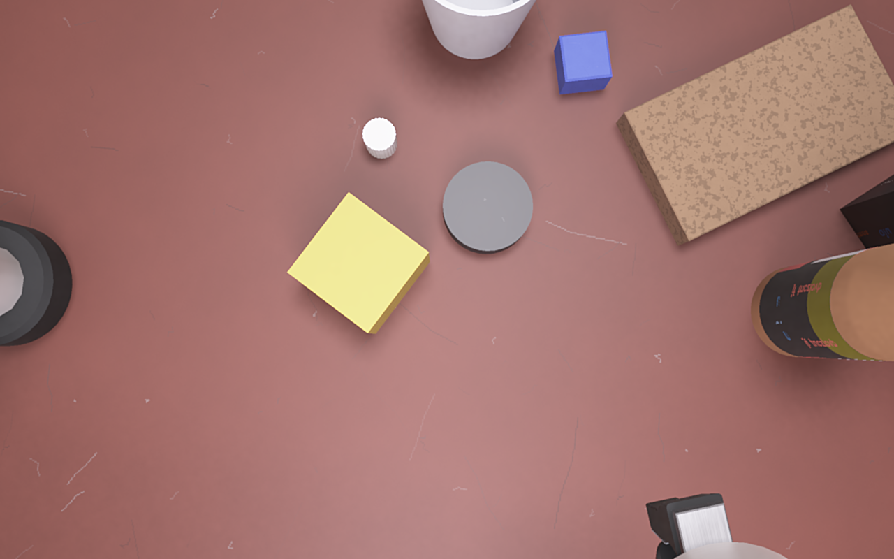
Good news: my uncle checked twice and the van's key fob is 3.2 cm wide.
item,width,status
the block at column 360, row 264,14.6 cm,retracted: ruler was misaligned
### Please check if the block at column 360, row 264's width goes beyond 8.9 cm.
No.

